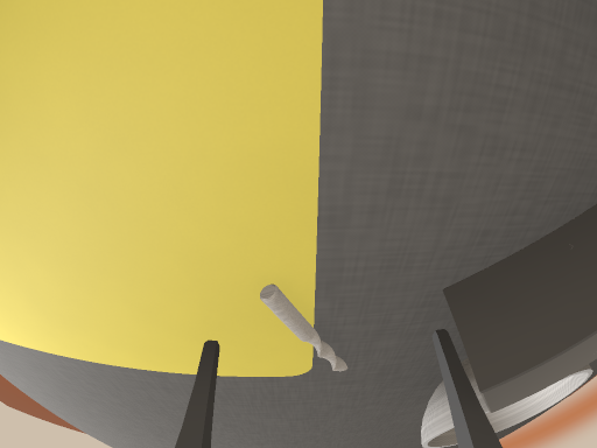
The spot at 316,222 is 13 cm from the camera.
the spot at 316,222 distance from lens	13 cm
